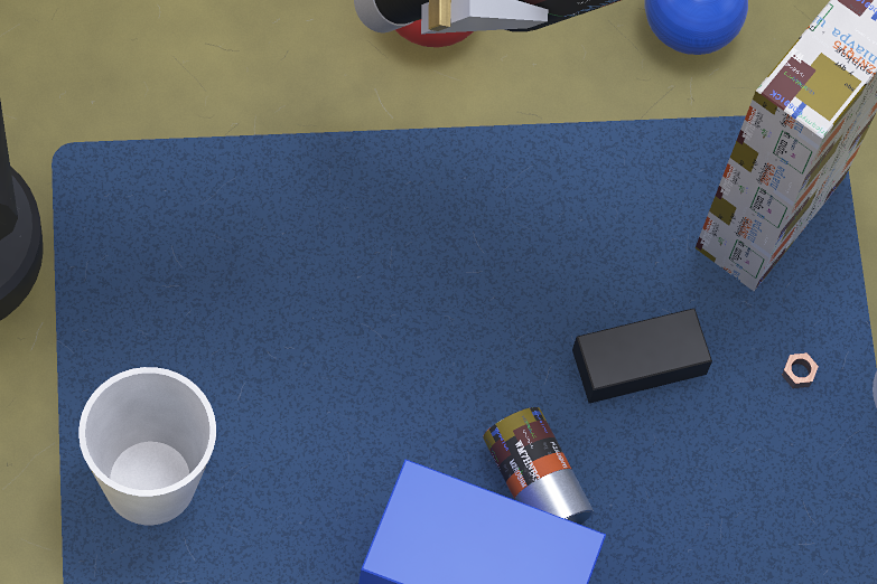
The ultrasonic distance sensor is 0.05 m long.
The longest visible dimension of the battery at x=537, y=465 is 0.06 m.
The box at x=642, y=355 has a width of 0.03 m.
